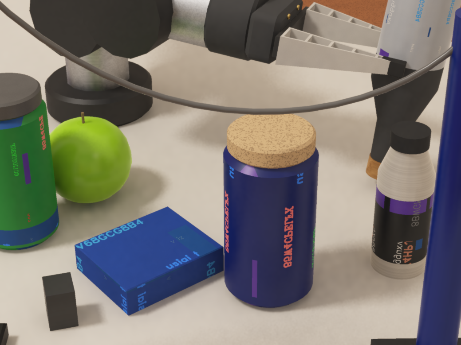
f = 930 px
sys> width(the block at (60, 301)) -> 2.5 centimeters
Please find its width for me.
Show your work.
Actual size ~ 2.5 cm (as stated)
So the width is 2.5 cm.
